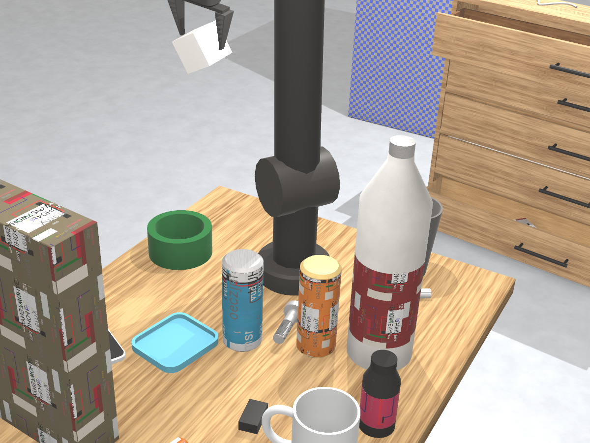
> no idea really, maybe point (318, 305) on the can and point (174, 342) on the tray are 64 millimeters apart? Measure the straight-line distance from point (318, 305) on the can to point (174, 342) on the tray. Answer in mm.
208 millimeters
